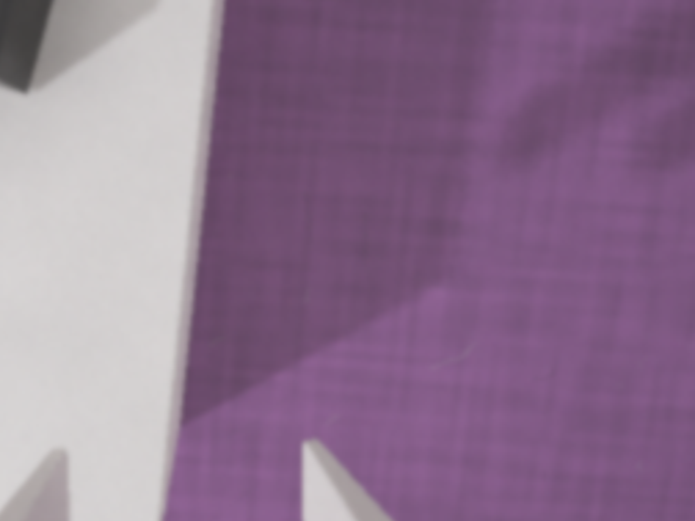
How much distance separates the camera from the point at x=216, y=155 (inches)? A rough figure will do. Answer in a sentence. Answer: The point at x=216, y=155 sits about 8 in away.
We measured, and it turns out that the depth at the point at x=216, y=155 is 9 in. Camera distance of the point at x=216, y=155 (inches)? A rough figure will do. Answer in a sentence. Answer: The answer is 9 in.
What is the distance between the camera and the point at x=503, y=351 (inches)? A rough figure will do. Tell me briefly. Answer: 10 in from the camera.
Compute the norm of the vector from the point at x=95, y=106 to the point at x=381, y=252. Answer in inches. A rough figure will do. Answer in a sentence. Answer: It comes to 5 in.
